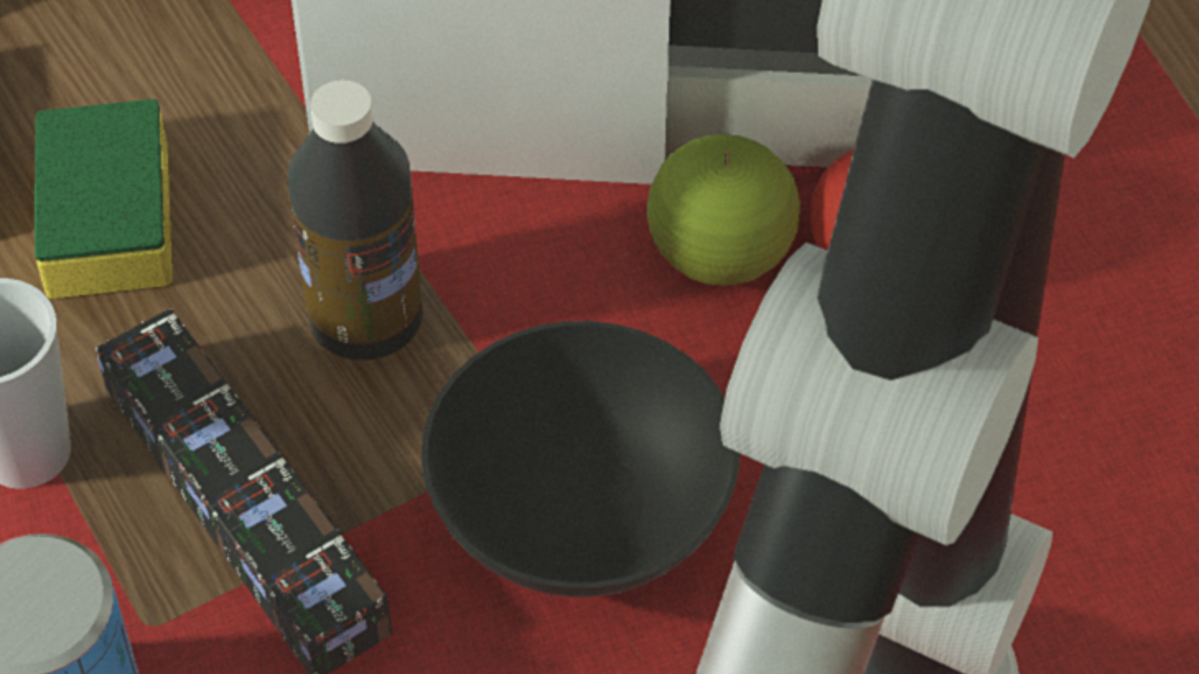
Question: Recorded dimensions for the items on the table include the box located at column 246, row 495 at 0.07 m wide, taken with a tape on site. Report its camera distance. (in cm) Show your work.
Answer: Physical span = 7.0 cm (your figure)
Opposite edges: (201, 521), (286, 461)
Apparent span = √((286 - 201)² + (521 - 461)²) = 104 px
Focal length ≈ 2470 px
Depth = focal length × physical span / apparent span = 2470 × 7.0 / 104 = 166.2 cm
